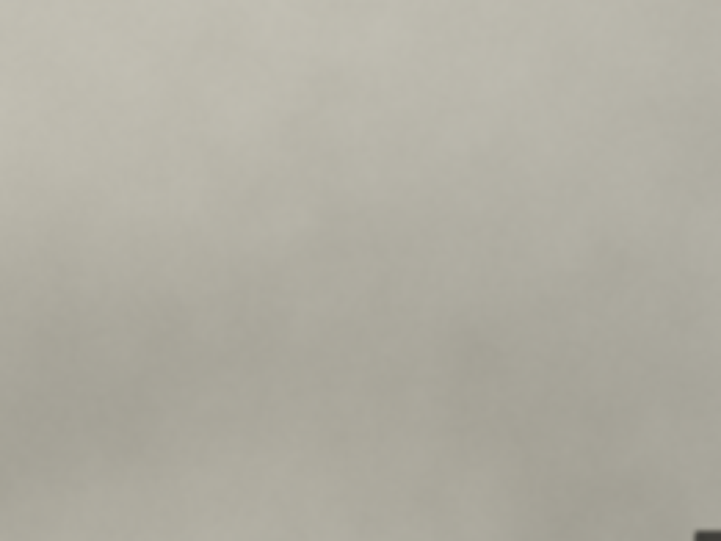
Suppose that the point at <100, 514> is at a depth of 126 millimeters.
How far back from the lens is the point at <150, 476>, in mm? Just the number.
125
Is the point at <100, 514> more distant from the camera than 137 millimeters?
no
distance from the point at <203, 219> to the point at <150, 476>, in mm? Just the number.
27
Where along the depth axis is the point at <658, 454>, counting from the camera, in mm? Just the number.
128
